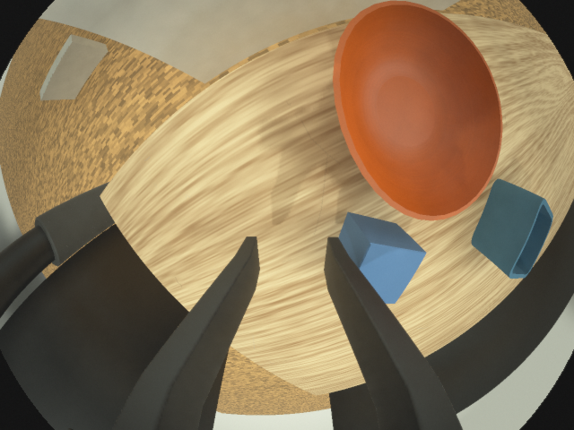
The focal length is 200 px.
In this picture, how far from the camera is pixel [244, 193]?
133 millimeters
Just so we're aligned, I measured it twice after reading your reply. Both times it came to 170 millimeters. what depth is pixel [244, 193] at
170 millimeters
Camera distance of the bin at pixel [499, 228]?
144 millimeters
